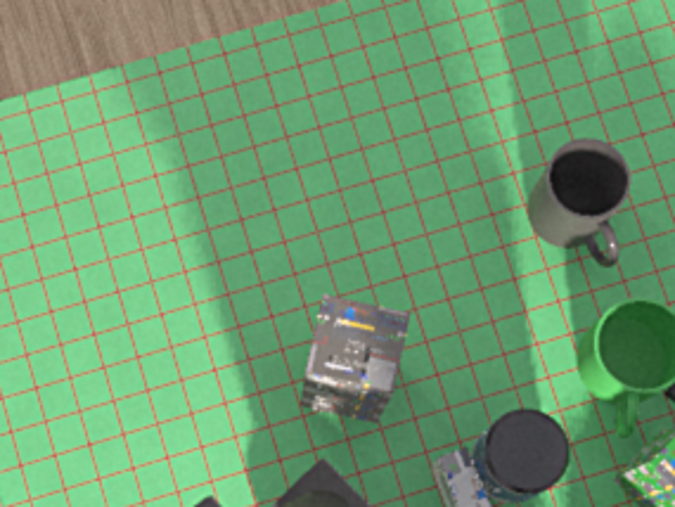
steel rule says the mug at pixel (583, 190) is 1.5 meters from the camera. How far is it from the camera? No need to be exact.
It's 1.5 meters away.
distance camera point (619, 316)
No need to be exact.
It's 1.5 meters away.
